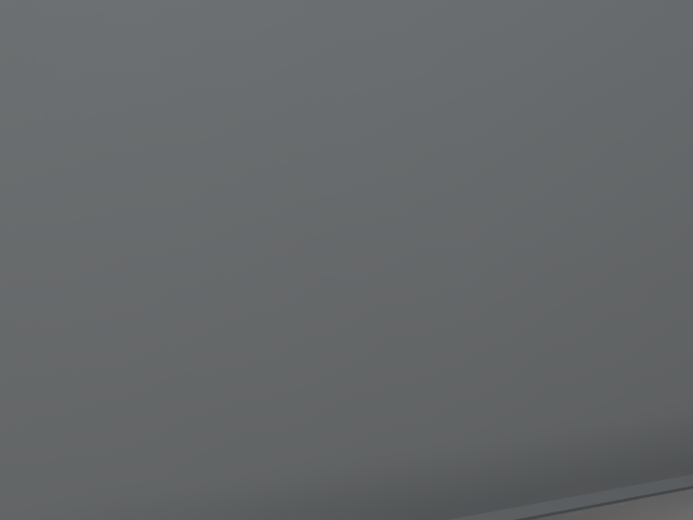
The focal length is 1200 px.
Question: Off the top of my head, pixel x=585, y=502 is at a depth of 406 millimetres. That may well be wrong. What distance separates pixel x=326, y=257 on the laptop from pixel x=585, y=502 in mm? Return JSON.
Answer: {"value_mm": 182}

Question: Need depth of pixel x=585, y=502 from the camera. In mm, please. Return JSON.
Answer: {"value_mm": 464}

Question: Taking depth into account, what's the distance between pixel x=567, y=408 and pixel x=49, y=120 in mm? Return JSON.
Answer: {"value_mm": 224}

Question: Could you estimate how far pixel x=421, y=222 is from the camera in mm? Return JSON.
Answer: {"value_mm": 348}

